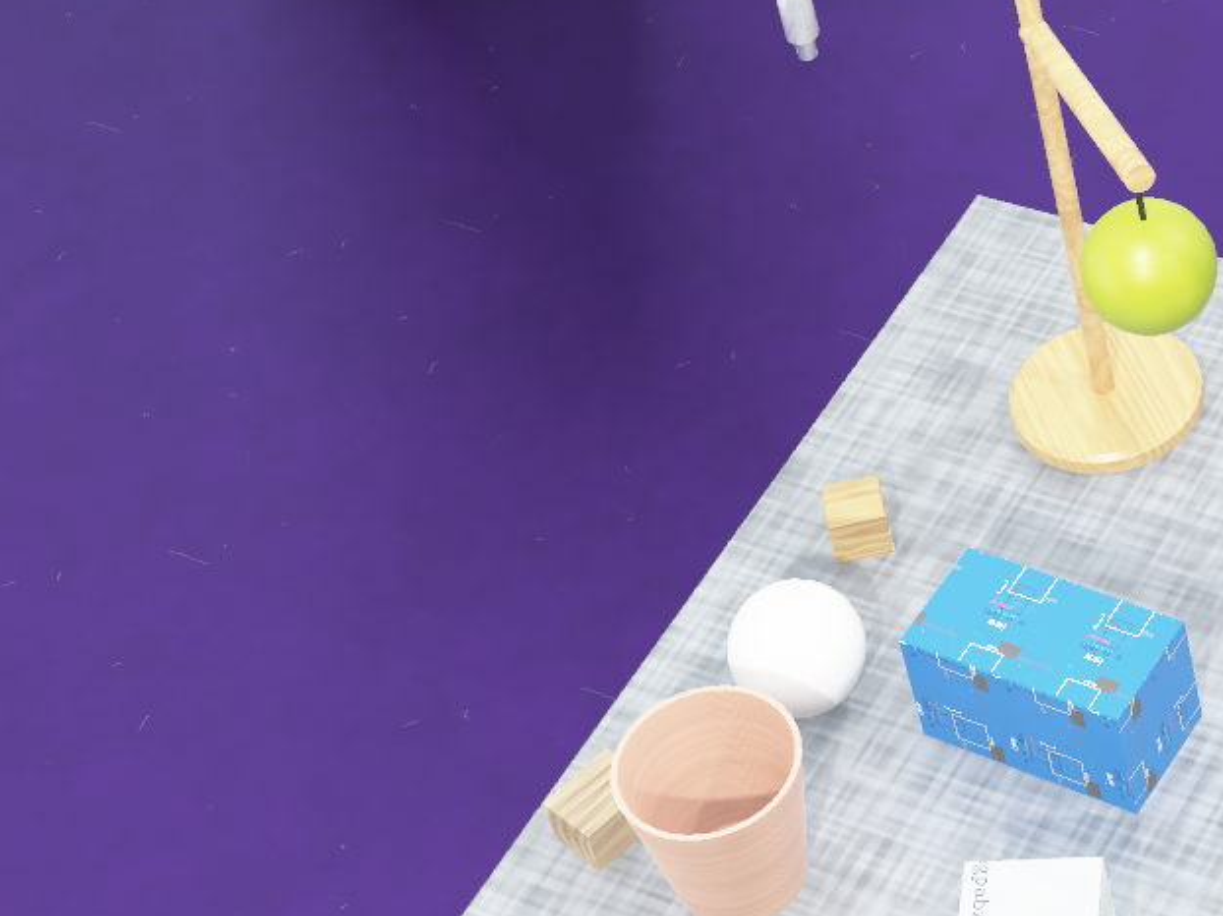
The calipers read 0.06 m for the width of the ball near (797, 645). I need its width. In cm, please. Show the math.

Actual size = 6.0 cm (from the question)
No estimate is needed, so the answer is 6.0 cm.
